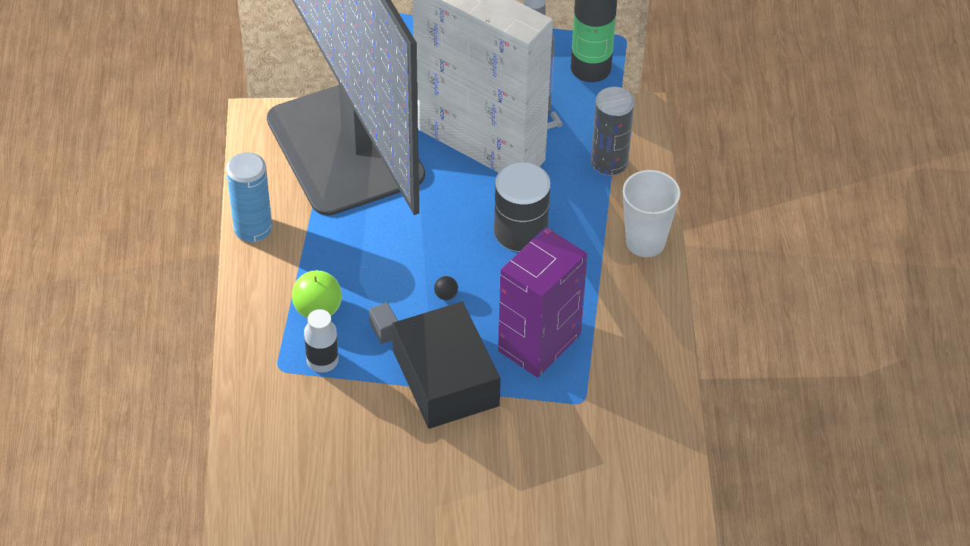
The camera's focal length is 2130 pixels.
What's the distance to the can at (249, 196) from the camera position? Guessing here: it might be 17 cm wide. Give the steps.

Actual span ≈ 5.3 cm
Endpoints: (229, 199), (268, 195)
Apparent span = sqrt((268 - 229)^2 + (199 - 195)^2) = 39 px
Depth = focal length * actual span / apparent span = 2130 * 5.3 / 39 = 289.5 cm
